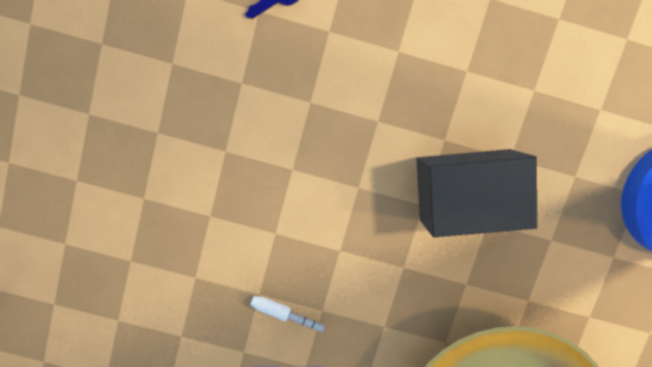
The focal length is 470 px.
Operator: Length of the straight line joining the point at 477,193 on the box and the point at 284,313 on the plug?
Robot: about 16.6 cm
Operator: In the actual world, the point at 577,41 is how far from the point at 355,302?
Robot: about 24.7 cm
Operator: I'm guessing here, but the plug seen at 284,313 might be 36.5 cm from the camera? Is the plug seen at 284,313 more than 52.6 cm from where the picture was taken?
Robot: no
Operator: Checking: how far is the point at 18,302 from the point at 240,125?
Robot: about 22.3 cm
